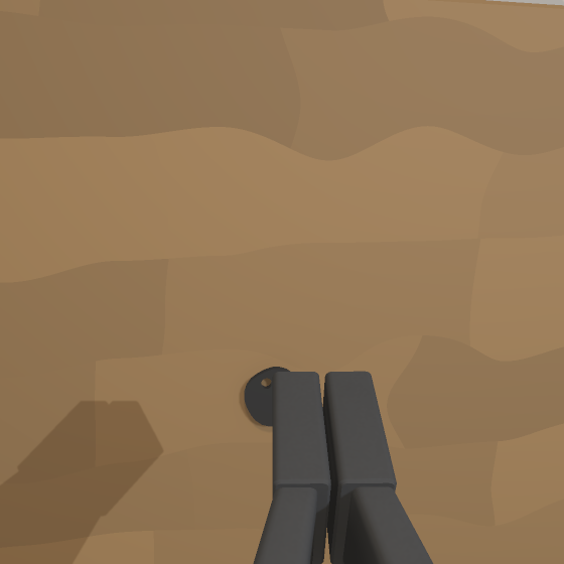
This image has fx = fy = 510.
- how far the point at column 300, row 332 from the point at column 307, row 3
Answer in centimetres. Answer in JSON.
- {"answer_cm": 11.3}
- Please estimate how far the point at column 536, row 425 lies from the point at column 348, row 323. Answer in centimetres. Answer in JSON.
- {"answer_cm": 9}
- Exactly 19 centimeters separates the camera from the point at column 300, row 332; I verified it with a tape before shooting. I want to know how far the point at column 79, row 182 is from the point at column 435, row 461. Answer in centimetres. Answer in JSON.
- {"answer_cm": 17.1}
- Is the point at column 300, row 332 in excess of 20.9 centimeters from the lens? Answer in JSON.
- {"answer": false}
